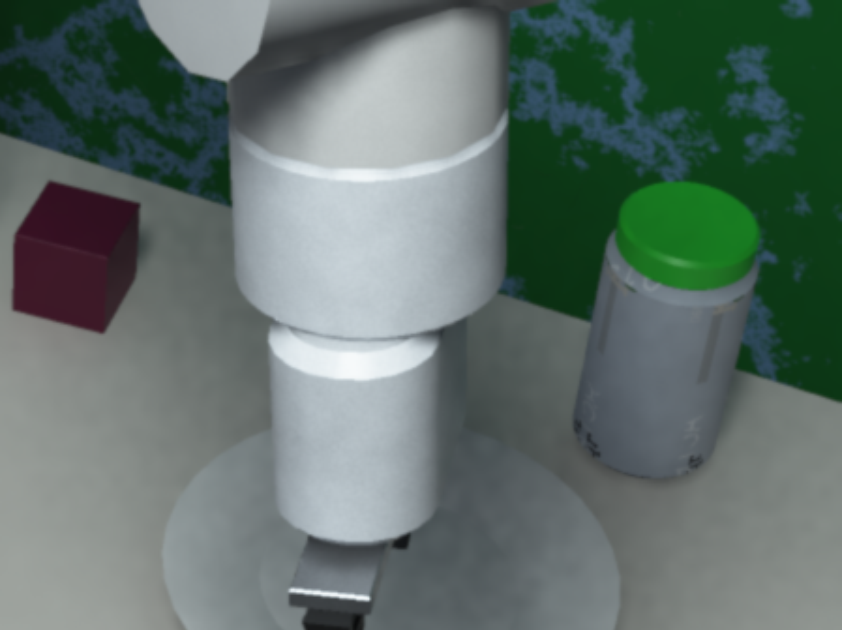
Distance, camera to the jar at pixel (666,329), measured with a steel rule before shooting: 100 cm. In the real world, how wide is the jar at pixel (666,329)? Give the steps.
Distance ~ 100.0 cm (your figure)
Opposite edges: (592, 311), (738, 347)
Apparent size = sqrt((738 - 592)**2 + (347 - 311)**2) = 150 px
Focal length ~ 2820 px
True size = distance * apparent size / focal length = 100.0 * 150 / 2820 = 5.3 cm
